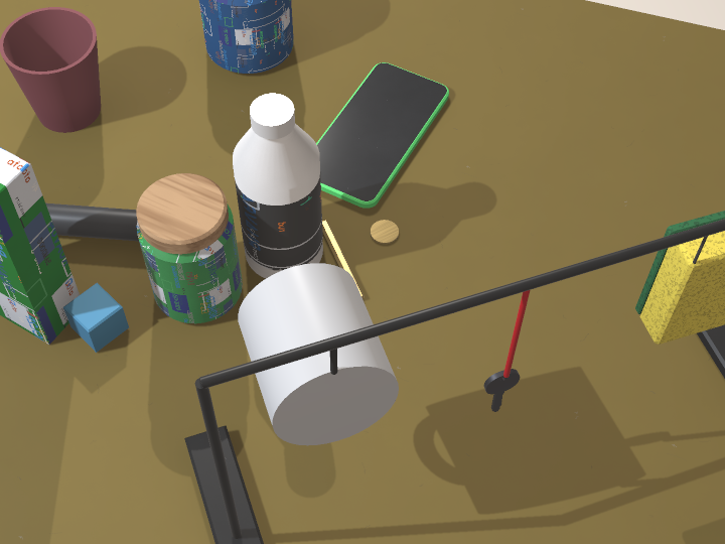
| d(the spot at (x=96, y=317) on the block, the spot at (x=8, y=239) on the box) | 105 mm |
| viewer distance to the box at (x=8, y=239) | 704 mm |
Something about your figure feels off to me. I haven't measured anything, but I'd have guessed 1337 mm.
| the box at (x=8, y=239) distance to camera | 704 mm |
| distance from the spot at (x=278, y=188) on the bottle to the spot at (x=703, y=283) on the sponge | 287 mm |
